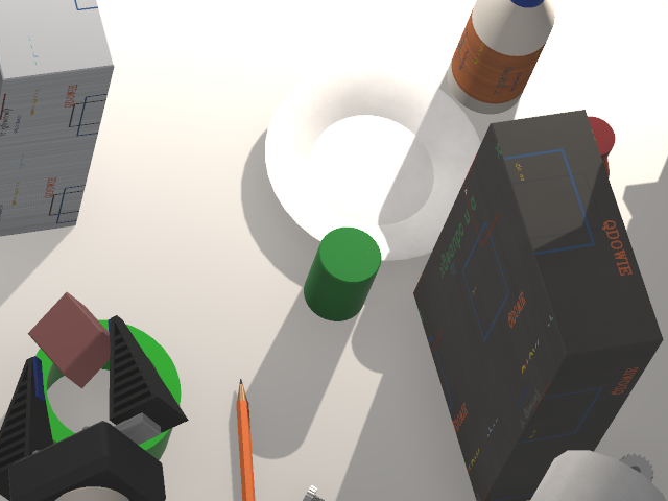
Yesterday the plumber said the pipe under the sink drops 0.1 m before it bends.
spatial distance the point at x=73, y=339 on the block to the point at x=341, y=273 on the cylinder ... 0.4 m
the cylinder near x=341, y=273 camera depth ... 2.1 m
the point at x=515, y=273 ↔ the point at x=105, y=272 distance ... 0.3 m
